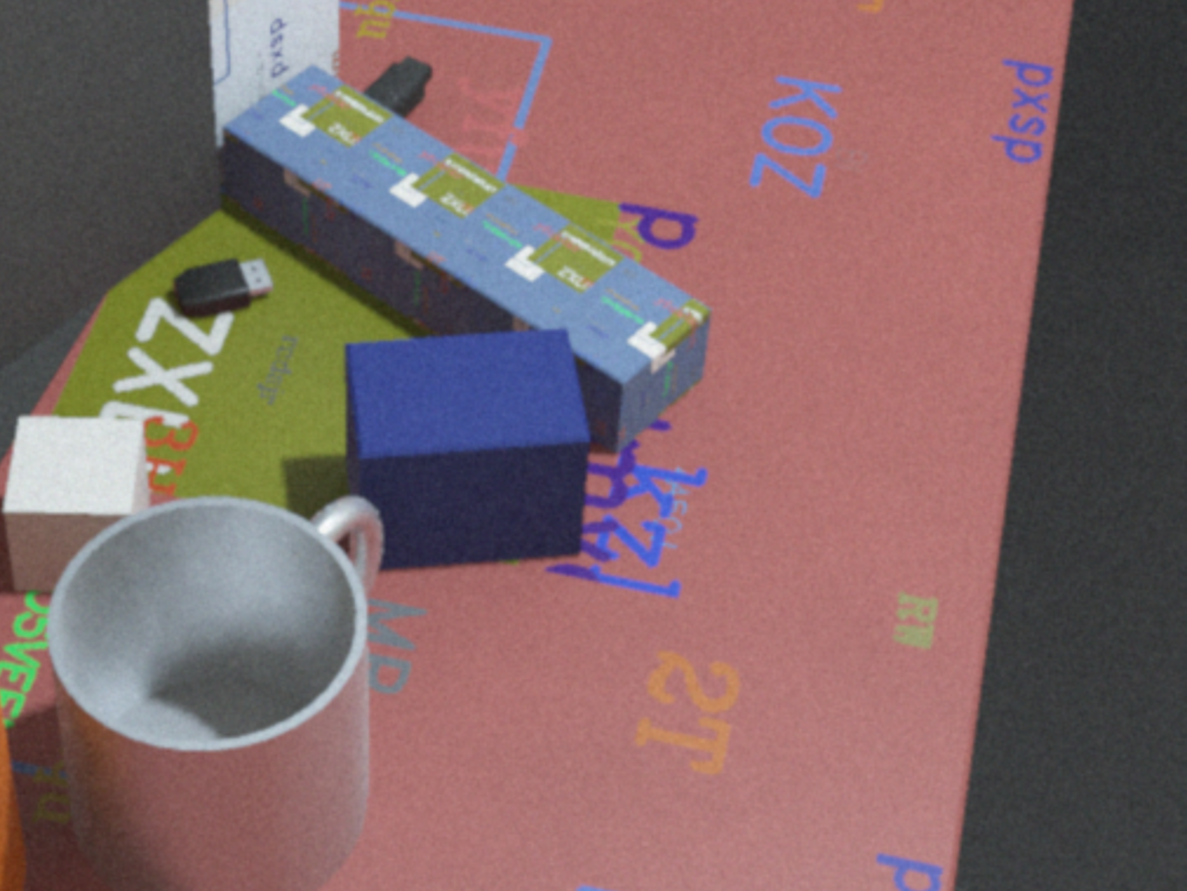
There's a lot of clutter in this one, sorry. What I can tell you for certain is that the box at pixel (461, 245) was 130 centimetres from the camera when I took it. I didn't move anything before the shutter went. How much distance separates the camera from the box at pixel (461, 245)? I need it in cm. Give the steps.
Depth = 130.0 cm (your figure)
So the depth is 130.0 cm.
